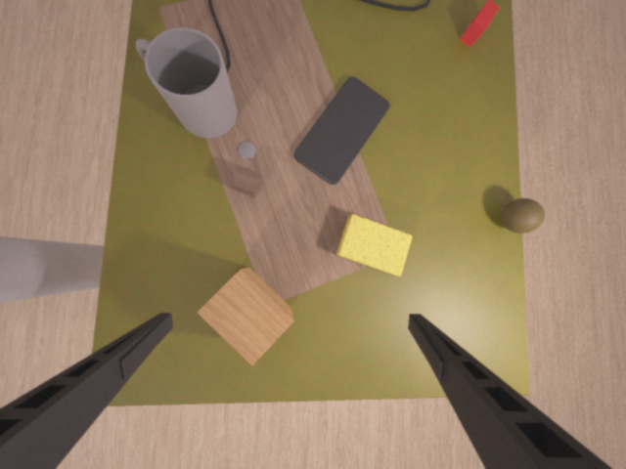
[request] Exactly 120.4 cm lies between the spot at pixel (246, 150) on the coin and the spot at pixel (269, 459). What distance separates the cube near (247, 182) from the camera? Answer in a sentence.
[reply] That's 38.7 cm.
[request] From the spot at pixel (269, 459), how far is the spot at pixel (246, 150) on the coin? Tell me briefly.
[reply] 120.4 cm
